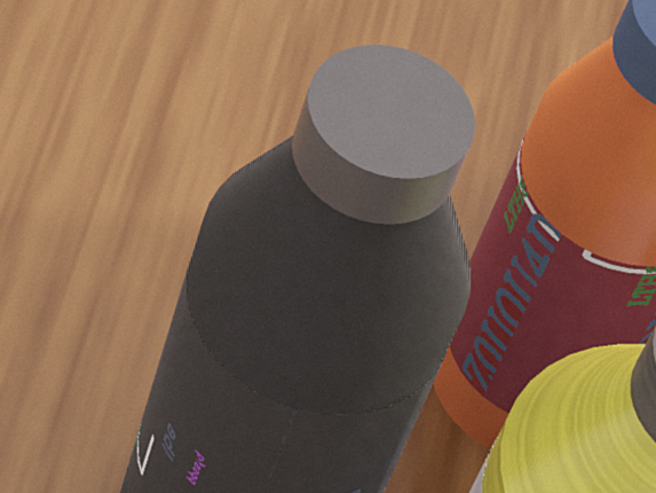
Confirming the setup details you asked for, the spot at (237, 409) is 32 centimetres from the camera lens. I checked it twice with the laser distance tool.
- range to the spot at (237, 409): 32 centimetres.
